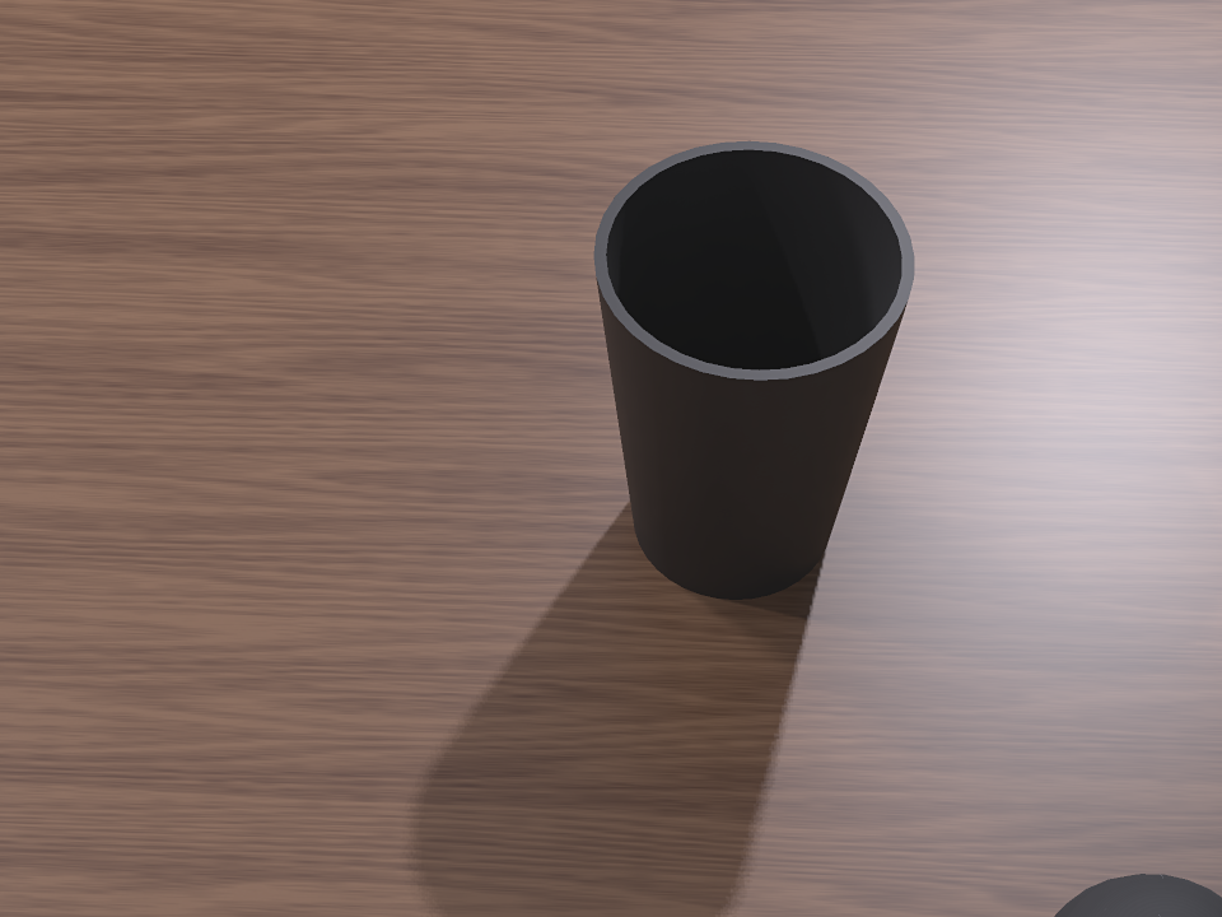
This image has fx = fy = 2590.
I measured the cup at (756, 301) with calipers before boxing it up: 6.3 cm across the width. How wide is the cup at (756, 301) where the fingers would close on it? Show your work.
Real span: about 6.3 cm (from the question)
Answer: 6.3 cm
